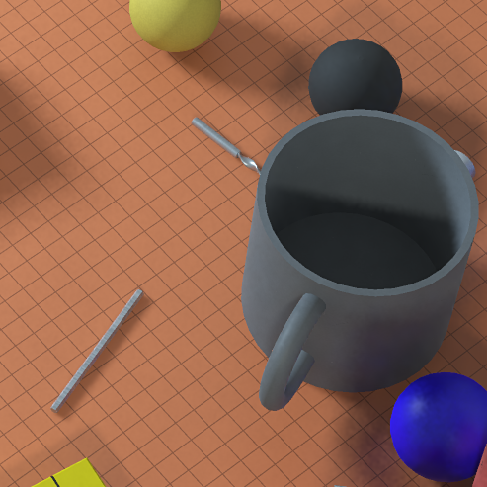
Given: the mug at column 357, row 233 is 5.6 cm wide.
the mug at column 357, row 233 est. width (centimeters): 5.6
